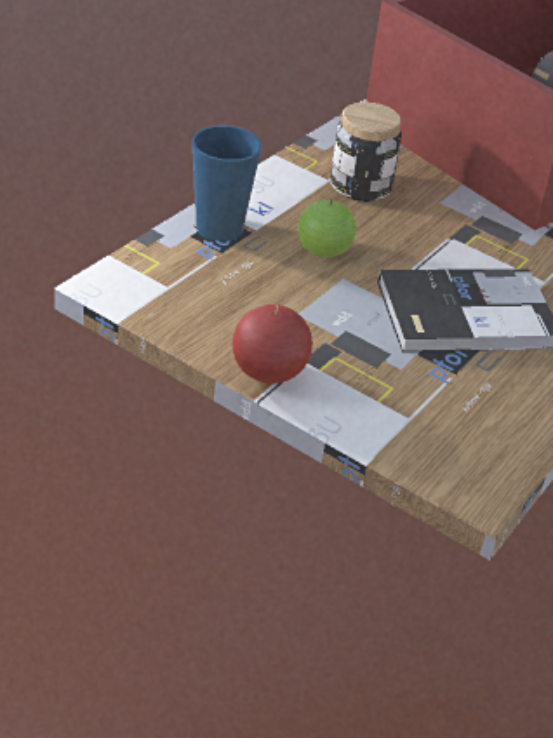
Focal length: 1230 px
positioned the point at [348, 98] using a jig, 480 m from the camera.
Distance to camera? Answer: Roughly 3.46 m. The 480 m figure must have the wrong number or unit.
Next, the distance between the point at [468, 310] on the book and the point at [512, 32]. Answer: 0.6 m.
